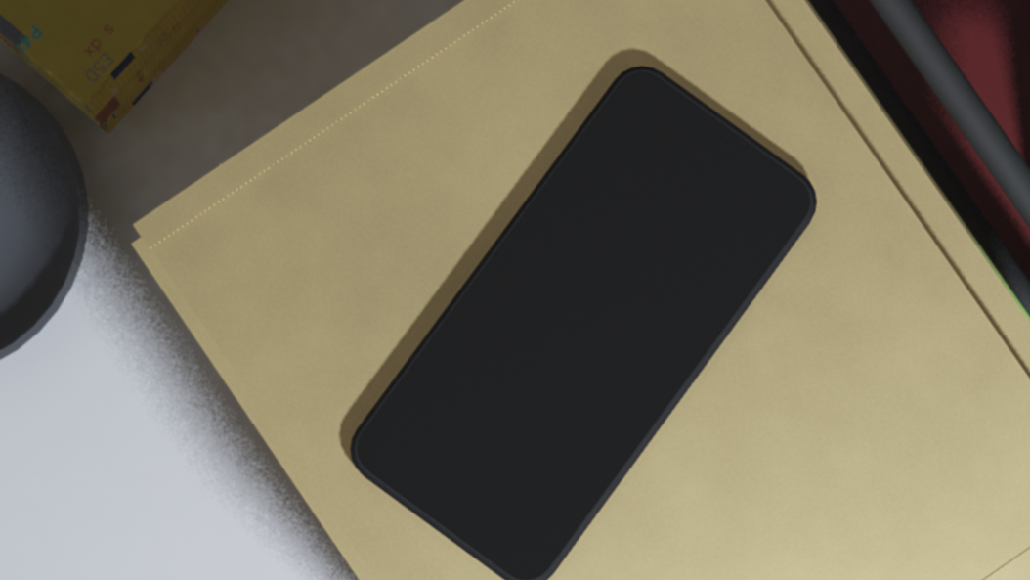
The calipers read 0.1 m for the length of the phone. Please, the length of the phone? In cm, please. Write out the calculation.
Actual size = 10.0 cm (your figure)
Answer: 10.0 cm
